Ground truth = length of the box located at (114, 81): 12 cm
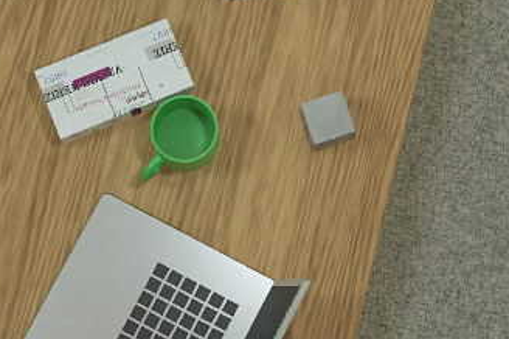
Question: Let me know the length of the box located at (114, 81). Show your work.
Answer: Physical size = 12.0 cm (your figure)
No estimate is needed, so the answer is 12.0 cm.
